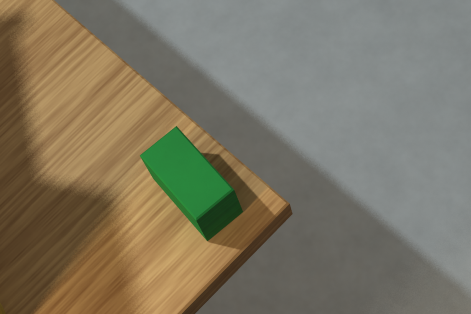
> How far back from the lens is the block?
82.5 cm
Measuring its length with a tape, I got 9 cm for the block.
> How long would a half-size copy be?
4.5 cm
